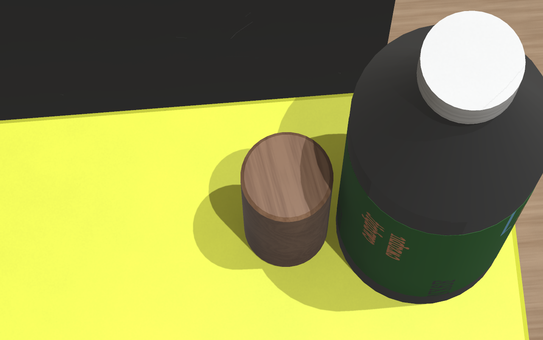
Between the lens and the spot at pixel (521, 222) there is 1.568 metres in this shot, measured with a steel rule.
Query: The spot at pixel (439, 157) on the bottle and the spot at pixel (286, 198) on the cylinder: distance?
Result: 0.095 metres
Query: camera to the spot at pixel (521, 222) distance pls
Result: 1.568 metres
